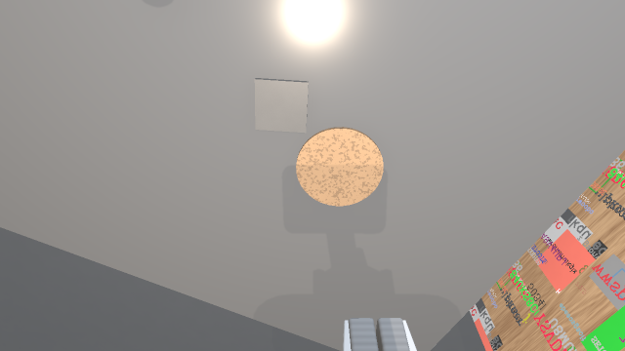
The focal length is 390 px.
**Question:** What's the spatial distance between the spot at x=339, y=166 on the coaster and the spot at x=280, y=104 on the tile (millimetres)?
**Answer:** I get 84 mm.

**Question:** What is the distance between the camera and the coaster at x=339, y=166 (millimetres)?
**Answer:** Around 389 mm.

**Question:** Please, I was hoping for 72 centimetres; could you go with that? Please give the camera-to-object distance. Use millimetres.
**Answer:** It's about 389 mm away.

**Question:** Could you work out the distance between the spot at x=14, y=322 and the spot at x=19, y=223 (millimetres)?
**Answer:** Straight line: 1363 mm.

